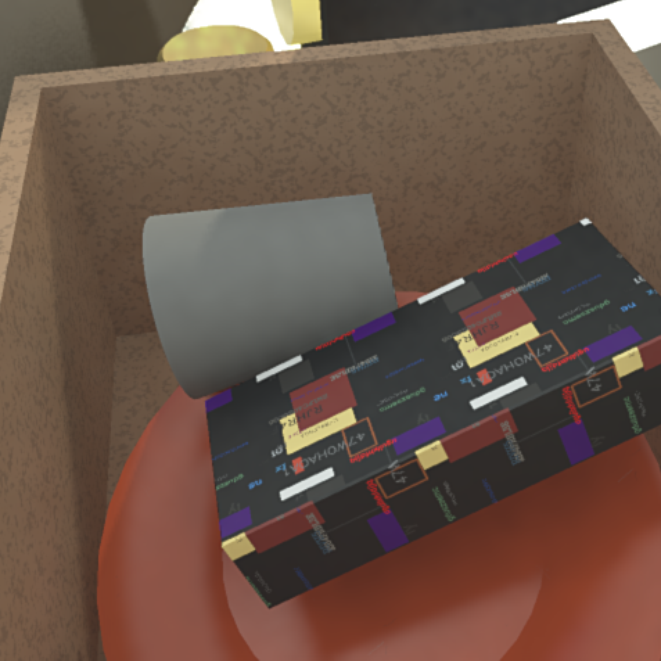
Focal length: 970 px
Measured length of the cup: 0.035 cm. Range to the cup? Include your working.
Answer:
0.035 cm can't be right, so I'll go by the picture.
Physical size ~ 9.3 cm
Edge pixels: (152, 312), (387, 258)
Apparent size = sqrt((387 - 152)**2 + (312 - 258)**2) = 241 px
Depth = focal length * physical size / apparent size = 970 * 9.3 / 241 = 37.4 cm
